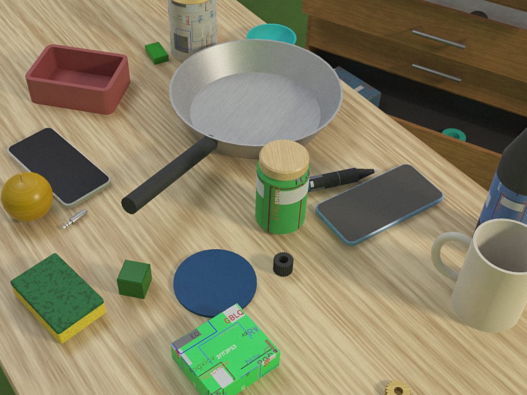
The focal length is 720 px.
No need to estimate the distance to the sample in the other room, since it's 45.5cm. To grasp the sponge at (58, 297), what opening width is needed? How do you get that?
Distance ~ 78.3 cm
Edge pixels: (35, 317), (79, 276)
Apparent size = sqrt((79 - 35)**2 + (317 - 276)**2) = 60 px
Real size = distance * apparent size / focal length = 78.3 * 60 / 720 = 6.5 cm
